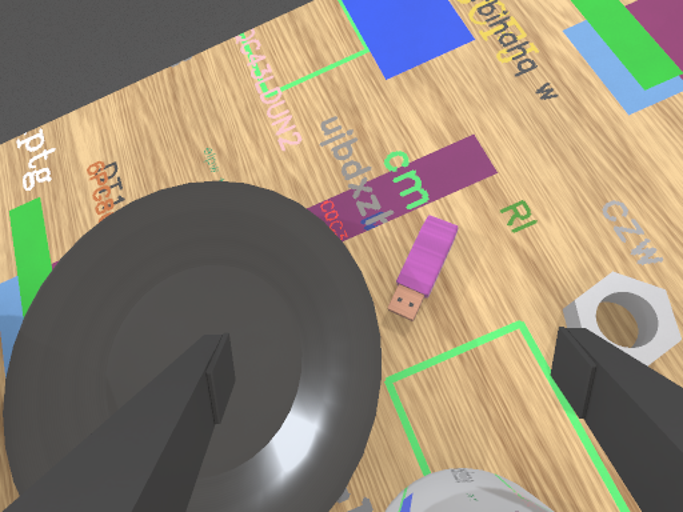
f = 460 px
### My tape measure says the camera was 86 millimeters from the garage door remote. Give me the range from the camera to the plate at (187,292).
218 millimeters.

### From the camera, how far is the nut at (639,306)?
177 millimeters.

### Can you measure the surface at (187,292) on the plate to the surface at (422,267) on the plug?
110 millimeters.

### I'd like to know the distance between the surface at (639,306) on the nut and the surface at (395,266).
96 millimeters.

